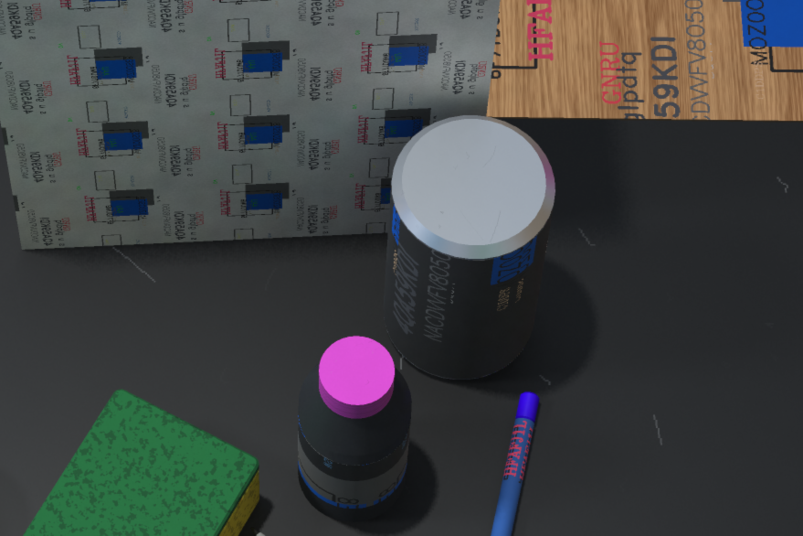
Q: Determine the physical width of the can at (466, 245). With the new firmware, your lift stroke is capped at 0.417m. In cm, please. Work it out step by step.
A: Depth ≈ 120.5 cm
Endpoints: (388, 236), (543, 258)
Size in pixels = √((543 - 388)² + (258 - 236)²) = 157 px
Focal length ≈ 2960 px
Real size = depth · size in pixels / focal length = 120.5 · 157 / 2960 = 6.4 cm
